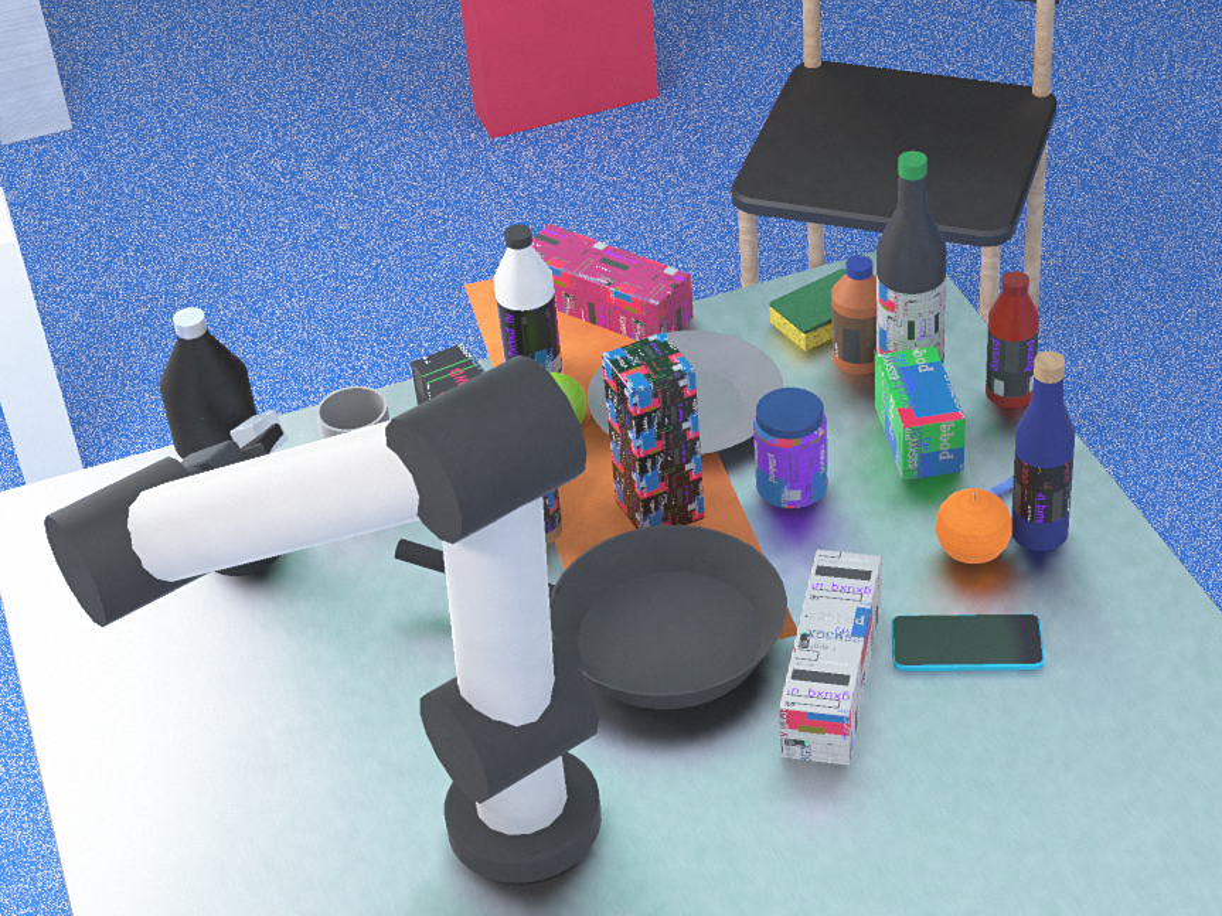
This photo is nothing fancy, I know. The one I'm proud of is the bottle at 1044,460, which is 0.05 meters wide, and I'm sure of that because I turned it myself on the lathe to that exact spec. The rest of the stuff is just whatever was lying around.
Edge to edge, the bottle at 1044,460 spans 0.05 meters.
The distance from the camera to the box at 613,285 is 2.32 meters.
